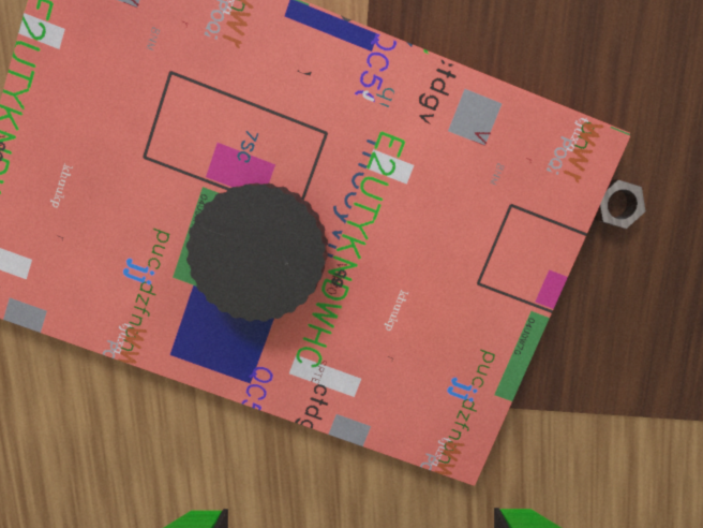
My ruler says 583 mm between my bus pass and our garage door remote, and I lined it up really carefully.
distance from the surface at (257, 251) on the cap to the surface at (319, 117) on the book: 42 mm
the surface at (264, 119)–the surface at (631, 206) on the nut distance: 113 mm
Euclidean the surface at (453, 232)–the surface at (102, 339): 110 mm
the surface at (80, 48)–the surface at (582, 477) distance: 204 mm
